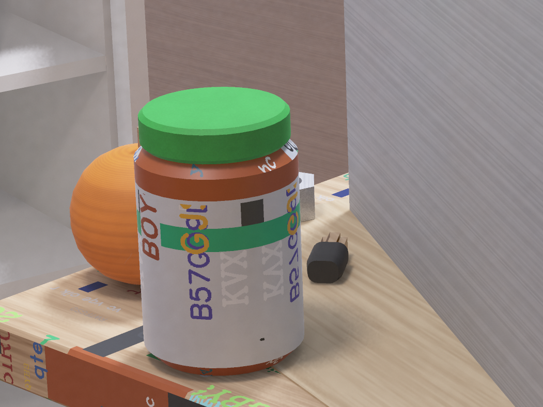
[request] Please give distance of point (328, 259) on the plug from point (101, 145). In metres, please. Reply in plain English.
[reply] That's roughly 1.062 m.
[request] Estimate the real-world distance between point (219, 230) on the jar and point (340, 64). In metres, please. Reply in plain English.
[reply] About 3.704 m apart.
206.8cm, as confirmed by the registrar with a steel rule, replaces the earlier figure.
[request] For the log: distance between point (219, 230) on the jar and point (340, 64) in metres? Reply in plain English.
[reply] 2.068 m, going by the figure you gave.
